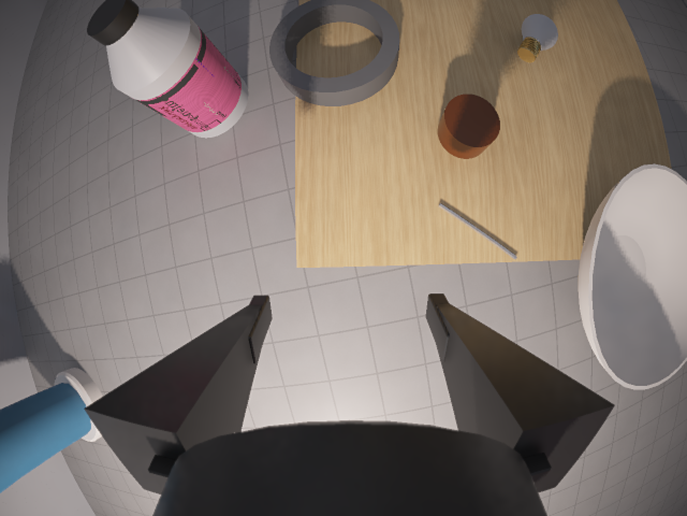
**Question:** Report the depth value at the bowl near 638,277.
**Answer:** 19.9 centimeters.

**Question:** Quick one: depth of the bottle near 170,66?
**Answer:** 14.4 centimeters.

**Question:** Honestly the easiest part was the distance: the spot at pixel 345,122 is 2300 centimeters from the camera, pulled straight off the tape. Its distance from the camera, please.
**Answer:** About 23 centimeters, going by the photo. Is 2300 centimeters a typo?

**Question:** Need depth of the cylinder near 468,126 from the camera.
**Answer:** 19.2 centimeters.

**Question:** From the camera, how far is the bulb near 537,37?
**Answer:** 18.4 centimeters.

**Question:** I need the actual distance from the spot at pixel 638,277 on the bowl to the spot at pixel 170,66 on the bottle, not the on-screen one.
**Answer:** 38.7 centimeters.

